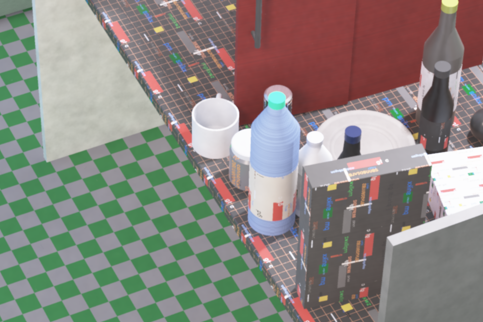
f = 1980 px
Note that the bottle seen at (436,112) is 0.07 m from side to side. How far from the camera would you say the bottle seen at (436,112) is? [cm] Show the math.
Physical size = 7.0 cm, as given
Edges: (422, 106), (453, 110)
Size in the image = sqrt((453 - 422)^2 + (110 - 106)^2) = 31 px
Depth = focal length * physical size / size in the image = 1980 * 7.0 / 31 = 447.1 cm
